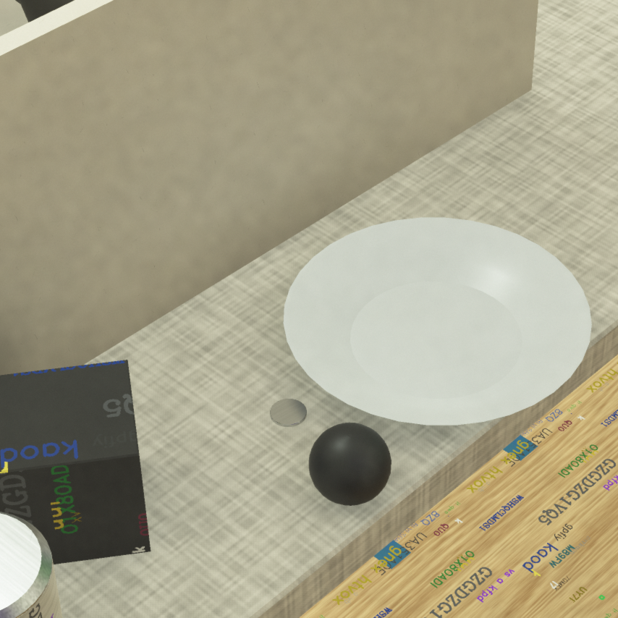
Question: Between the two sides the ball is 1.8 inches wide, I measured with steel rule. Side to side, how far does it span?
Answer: Width-wise, the ball comes in at 1.8 inches.

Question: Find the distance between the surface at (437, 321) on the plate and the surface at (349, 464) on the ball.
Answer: The direct distance between the surface at (437, 321) on the plate and the surface at (349, 464) on the ball works out to 6.6 inches.

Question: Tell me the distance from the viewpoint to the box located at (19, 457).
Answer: The range from the camera to the box located at (19, 457) is 37.3 inches.

